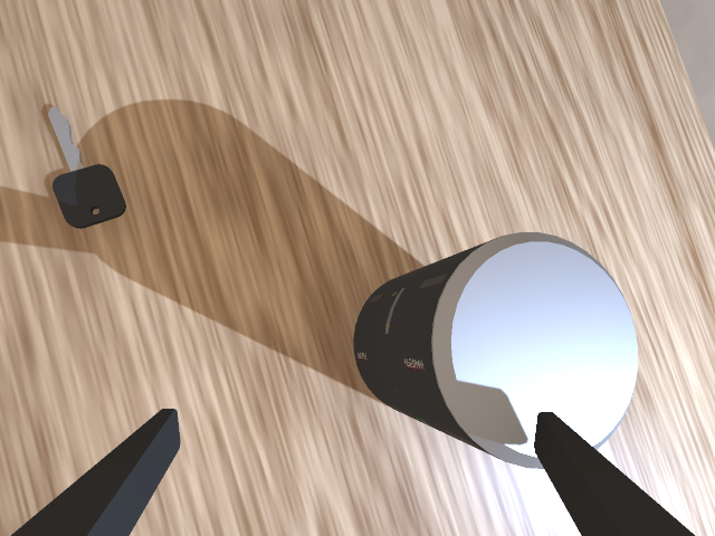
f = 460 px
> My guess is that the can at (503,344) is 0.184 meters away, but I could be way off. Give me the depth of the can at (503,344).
0.138 meters
